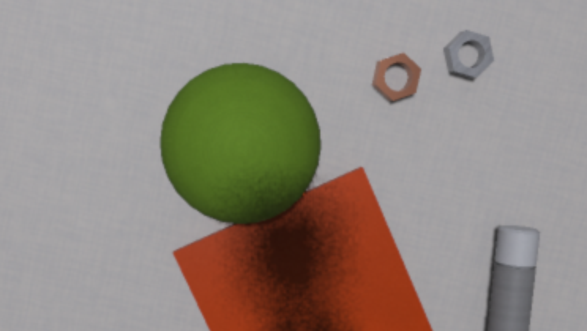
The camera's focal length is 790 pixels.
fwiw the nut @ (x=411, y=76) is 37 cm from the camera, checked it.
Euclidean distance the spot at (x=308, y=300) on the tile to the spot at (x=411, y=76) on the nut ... 12 cm
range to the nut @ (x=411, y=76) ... 37 cm
